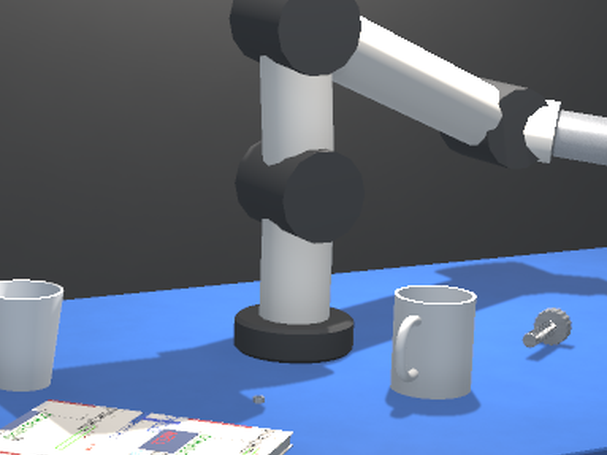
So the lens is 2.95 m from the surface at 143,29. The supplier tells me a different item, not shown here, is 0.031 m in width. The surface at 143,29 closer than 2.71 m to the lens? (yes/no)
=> No.
